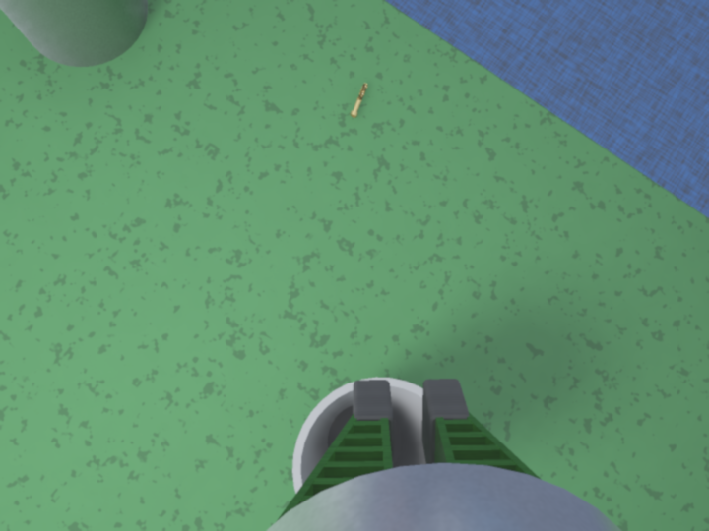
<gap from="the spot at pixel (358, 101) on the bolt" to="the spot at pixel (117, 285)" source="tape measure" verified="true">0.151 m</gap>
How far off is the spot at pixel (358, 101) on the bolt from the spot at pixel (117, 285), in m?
0.151 m
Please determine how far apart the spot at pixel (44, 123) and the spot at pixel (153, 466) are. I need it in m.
about 0.178 m
